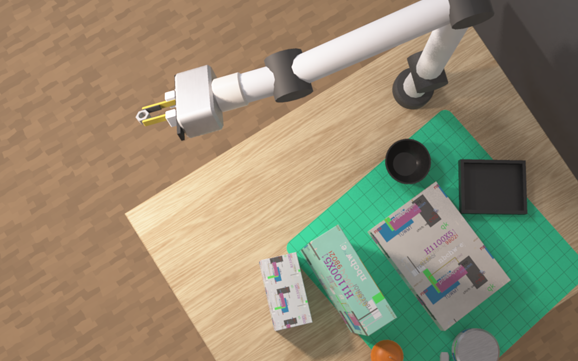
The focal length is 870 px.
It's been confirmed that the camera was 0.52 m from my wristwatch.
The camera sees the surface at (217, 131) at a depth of 2.44 m.
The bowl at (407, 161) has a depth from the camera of 1.7 m.
